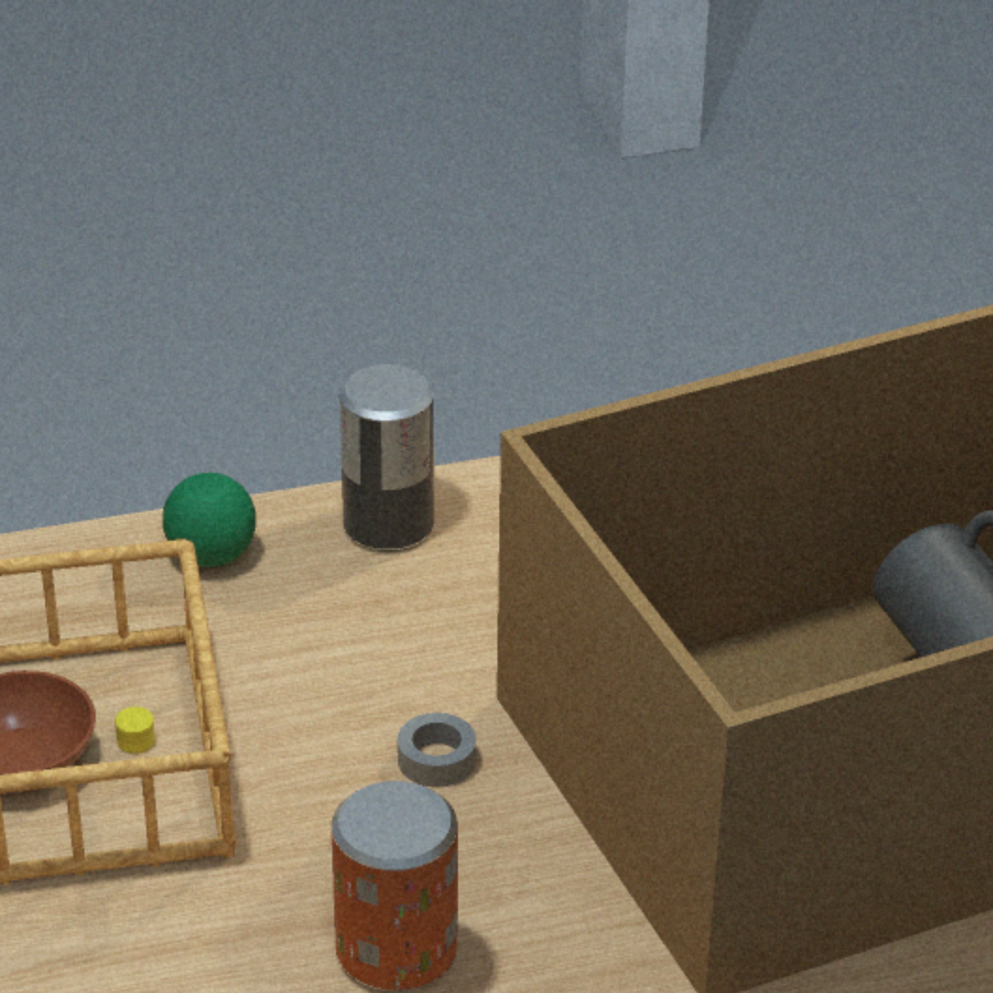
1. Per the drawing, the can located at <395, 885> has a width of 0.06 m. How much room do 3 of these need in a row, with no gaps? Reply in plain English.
It works out to 0.18 m.
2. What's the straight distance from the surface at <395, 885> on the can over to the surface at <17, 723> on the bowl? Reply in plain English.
Straight line: 0.3 m.
